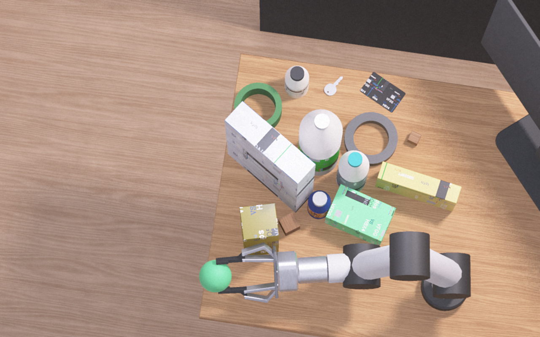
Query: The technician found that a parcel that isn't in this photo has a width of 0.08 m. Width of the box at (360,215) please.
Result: 0.09 m
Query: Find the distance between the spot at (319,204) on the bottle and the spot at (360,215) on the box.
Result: 0.1 m
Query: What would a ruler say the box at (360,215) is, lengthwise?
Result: 0.13 m
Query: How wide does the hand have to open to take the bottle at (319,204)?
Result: 0.05 m
